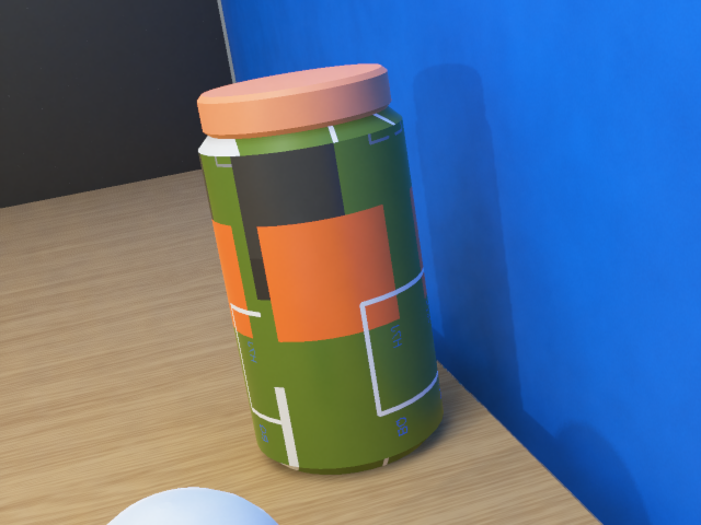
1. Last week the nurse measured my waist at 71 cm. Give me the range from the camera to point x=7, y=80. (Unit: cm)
about 103 cm
